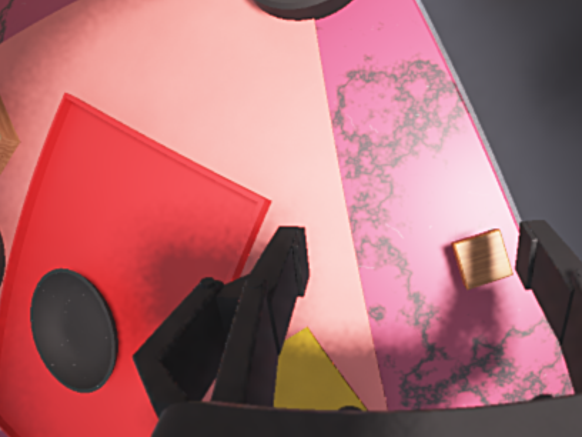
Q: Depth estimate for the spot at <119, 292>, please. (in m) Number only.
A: 0.297
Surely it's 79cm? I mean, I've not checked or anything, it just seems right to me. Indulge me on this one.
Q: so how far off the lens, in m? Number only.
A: 0.297
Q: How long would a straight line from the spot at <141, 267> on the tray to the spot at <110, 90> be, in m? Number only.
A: 0.133
